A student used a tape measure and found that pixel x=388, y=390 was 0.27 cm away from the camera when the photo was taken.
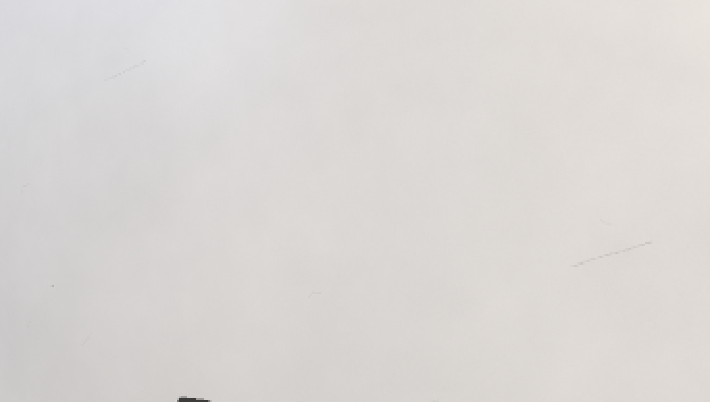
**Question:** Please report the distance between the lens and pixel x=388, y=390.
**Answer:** It looks closer to 0.271m, so I'd double-check that 0.27 cm.

